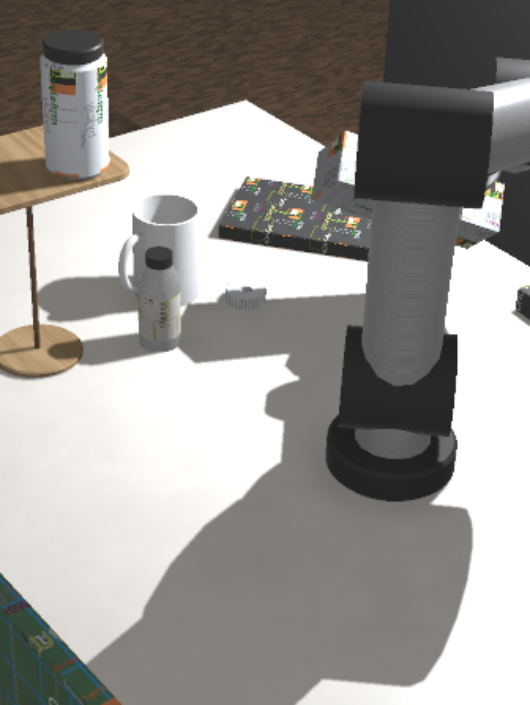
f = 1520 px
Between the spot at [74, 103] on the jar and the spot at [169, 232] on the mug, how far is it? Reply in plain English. Roughly 28 cm in a straight line.
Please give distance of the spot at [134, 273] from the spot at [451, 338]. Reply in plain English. That's roughly 47 cm.
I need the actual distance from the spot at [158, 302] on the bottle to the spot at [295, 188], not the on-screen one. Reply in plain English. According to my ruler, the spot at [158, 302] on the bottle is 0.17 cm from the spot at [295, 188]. About 41 cm, going by the photo. Is 0.17 cm a typo?
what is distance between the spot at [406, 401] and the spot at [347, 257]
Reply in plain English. I get 48 cm.
